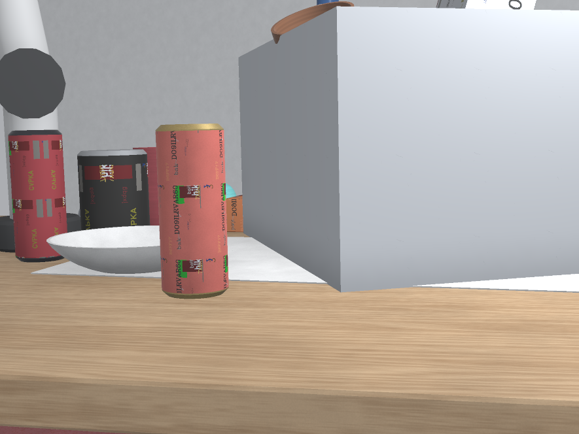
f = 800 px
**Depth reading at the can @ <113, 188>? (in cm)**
83 cm

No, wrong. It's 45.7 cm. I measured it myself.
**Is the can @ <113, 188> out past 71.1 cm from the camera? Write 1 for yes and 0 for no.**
0

